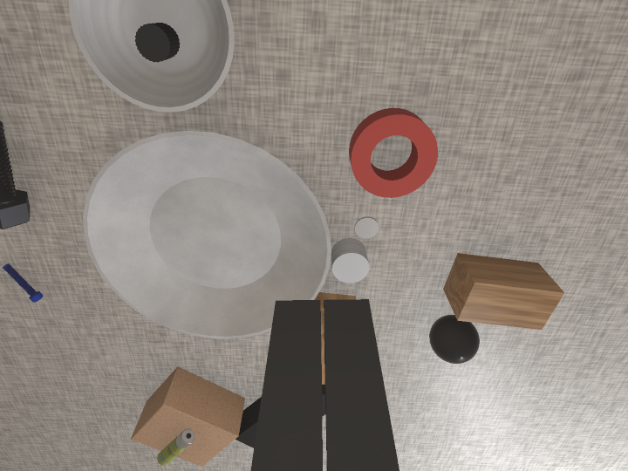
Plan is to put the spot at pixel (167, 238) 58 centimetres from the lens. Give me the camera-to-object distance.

31 centimetres.

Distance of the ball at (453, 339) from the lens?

32.5 centimetres.

